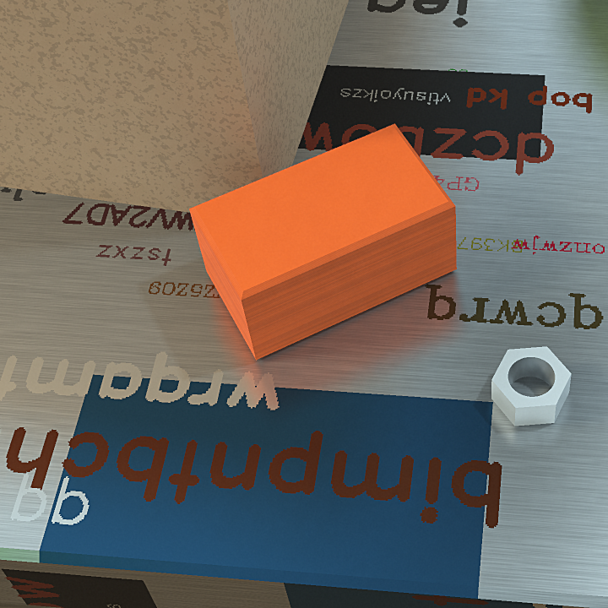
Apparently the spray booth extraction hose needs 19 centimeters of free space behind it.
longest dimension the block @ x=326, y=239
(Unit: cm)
5.9
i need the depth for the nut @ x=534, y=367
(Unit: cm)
30.2
